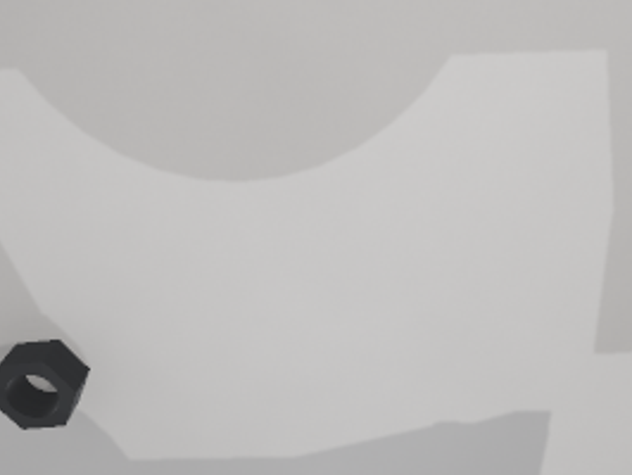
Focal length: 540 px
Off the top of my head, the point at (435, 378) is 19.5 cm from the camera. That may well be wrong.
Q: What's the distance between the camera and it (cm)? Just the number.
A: 11.8
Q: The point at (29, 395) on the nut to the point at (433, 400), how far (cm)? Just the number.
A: 8.8
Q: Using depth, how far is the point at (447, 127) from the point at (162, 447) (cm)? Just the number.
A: 9.3
